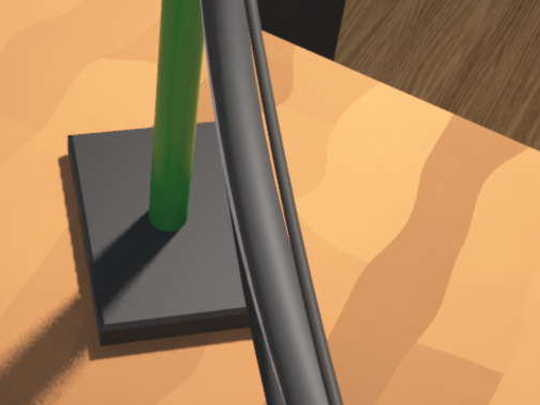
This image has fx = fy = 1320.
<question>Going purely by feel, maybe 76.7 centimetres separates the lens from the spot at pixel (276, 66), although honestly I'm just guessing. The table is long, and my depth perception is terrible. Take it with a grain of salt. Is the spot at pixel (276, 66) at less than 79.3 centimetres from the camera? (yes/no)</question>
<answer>Yes</answer>
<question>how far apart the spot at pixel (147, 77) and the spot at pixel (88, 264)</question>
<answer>I'd say 12.4 centimetres.</answer>
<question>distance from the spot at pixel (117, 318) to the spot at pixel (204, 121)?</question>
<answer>They're about 12.9 centimetres apart.</answer>
